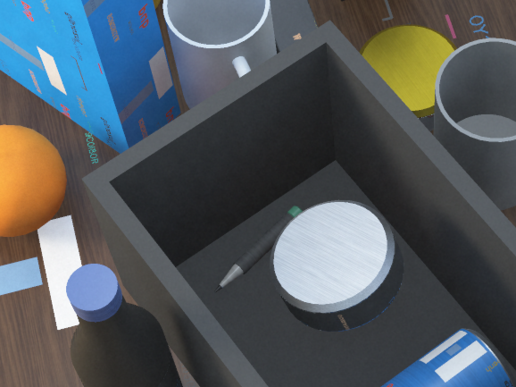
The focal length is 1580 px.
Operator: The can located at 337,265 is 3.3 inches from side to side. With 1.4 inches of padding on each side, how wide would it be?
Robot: 6.1 inches.
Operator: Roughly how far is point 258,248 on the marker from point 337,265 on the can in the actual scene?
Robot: Roughly 6.3 inches.
